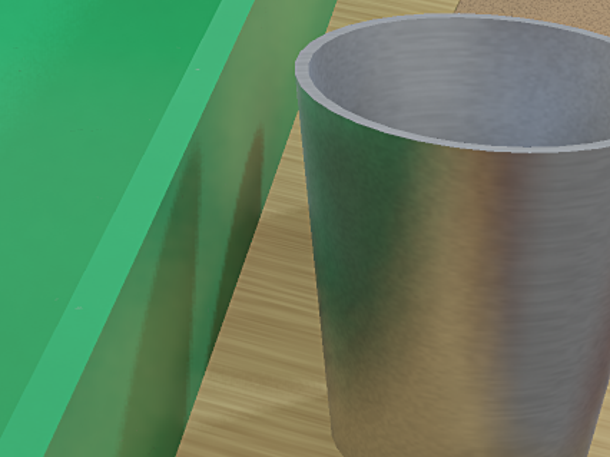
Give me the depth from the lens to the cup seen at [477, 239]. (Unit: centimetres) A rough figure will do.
Close to 46 centimeters.

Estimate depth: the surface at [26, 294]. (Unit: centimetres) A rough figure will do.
Its depth is about 58 centimeters.

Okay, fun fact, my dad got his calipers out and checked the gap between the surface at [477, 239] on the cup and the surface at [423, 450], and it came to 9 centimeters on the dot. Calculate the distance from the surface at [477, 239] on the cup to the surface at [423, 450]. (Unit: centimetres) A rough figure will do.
Straight line: 9 centimeters.

